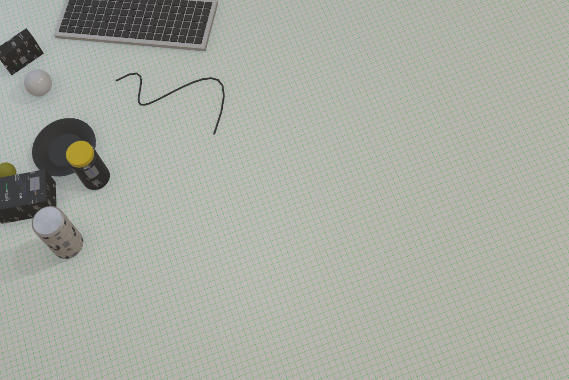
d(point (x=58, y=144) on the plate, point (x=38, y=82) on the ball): 0.14 meters.
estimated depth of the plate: 2.12 meters.
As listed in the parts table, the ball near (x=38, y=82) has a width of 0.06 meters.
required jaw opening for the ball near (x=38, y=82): 0.06 meters.
